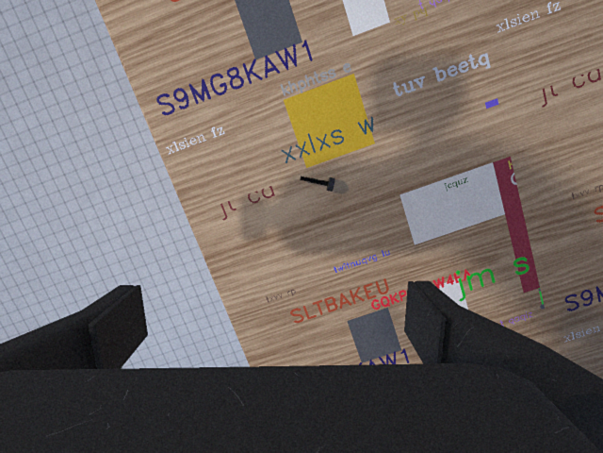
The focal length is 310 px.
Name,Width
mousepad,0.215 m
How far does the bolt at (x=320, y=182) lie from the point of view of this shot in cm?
21.3 cm
